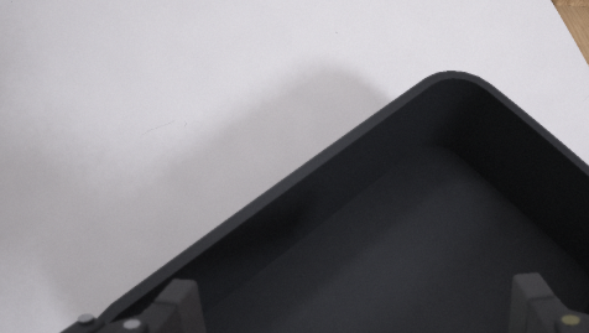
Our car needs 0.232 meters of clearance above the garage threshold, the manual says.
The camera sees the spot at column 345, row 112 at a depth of 0.287 meters.
